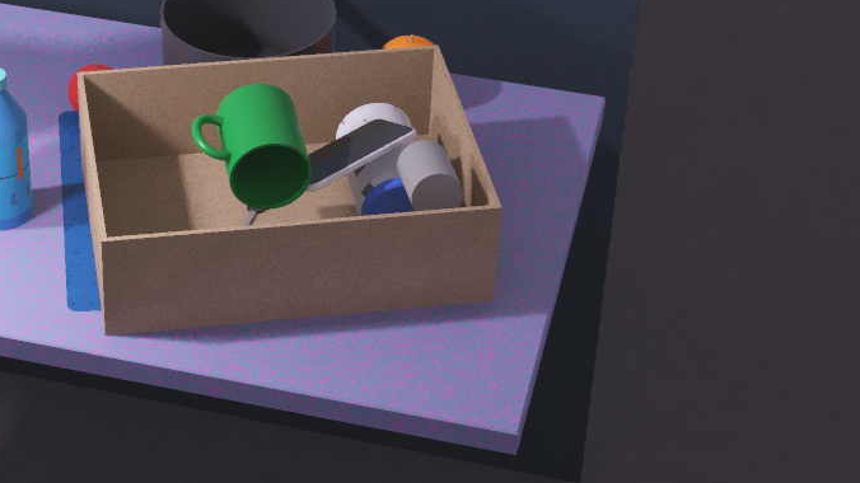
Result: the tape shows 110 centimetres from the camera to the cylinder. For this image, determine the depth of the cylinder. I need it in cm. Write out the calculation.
Distance = 110.0 cm (given)
There's nothing to calculate: the depth is 110.0 cm.
